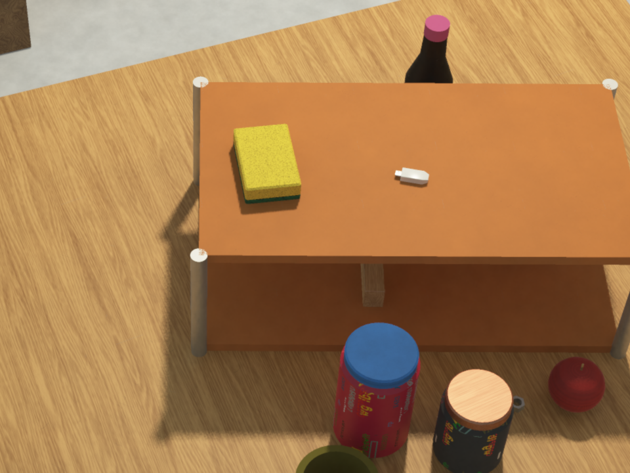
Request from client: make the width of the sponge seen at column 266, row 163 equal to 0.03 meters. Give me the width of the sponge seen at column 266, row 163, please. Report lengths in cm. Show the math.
Depth ≈ 178.1 cm
Edge pixels: (238, 169), (294, 158)
Apparent size = √((294 − 238)² + (169 − 158)²) = 57 px
Focal length ≈ 1570 px
Actual size = depth × apparent size ÷ focal length = 178.1 × 57 ÷ 1570 = 6.5 cm
